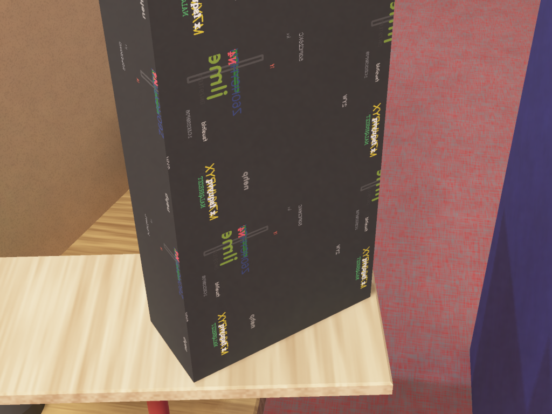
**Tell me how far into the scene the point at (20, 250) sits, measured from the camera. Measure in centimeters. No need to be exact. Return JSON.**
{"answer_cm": 59}

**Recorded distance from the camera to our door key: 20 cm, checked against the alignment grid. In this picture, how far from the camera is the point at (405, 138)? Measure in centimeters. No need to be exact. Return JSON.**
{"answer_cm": 209}

